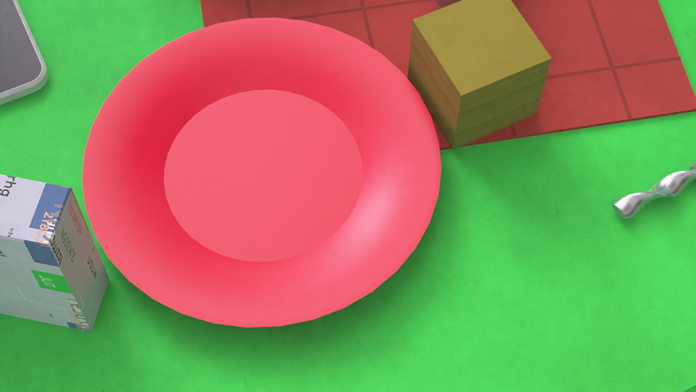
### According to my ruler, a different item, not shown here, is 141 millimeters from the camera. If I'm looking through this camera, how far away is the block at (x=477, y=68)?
530 millimeters

